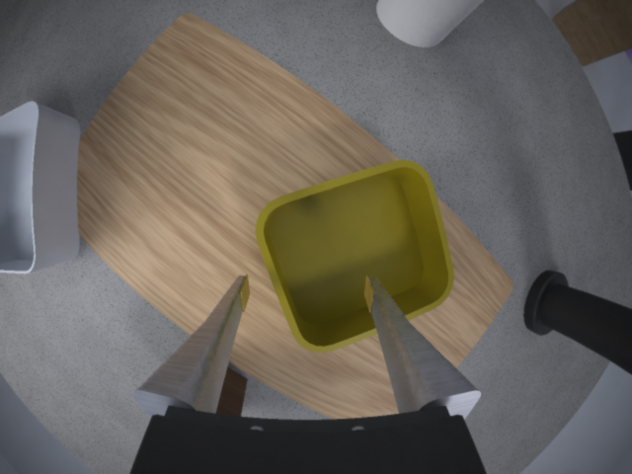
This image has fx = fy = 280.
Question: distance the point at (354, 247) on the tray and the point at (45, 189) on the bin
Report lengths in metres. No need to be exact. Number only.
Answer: 0.29

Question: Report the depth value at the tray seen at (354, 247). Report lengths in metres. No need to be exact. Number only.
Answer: 0.24

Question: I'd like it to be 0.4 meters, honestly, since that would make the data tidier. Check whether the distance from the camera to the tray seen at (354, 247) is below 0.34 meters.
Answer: Yes.

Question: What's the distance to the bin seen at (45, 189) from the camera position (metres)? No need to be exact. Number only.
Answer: 0.16

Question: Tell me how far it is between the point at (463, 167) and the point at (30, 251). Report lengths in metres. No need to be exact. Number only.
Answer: 0.5

